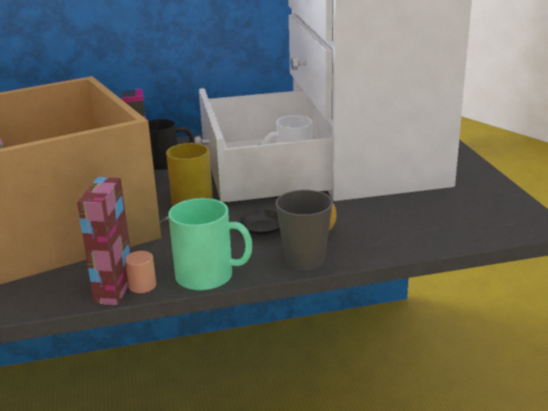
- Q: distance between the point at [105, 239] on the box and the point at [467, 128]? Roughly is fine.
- Approx. 260 centimeters.
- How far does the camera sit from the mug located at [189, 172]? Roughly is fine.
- Approx. 132 centimeters.
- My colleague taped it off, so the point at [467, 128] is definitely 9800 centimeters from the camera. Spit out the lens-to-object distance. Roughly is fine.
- About 335 centimeters, going by the photo. Is 9800 centimeters a typo?
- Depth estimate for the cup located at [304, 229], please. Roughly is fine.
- Approx. 112 centimeters.
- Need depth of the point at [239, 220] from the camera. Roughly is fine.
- Approx. 129 centimeters.
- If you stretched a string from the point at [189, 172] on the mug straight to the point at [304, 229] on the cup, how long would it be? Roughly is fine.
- Approx. 30 centimeters.
